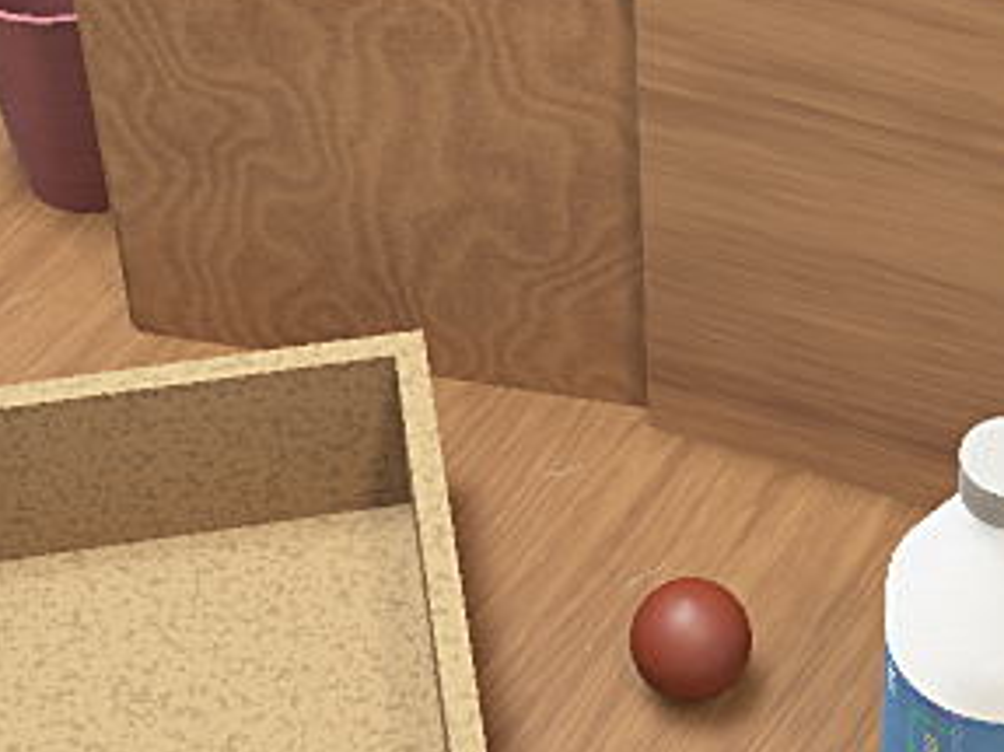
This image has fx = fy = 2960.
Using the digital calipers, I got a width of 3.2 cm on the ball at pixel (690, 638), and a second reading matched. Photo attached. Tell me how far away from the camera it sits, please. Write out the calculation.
True span ≈ 3.2 cm, as given
Opposite edges: (631, 640), (750, 640)
Apparent span = 750 − 631 = 119 px
Distance = focal length × true span ÷ apparent span = 2960 × 3.2 ÷ 119 = 79.6 cm
